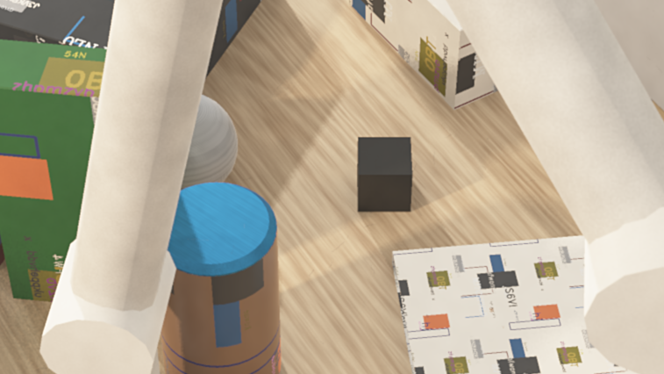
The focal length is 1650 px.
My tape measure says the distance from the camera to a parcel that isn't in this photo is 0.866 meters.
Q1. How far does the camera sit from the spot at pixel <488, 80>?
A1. 1.1 meters

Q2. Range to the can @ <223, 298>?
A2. 0.856 meters

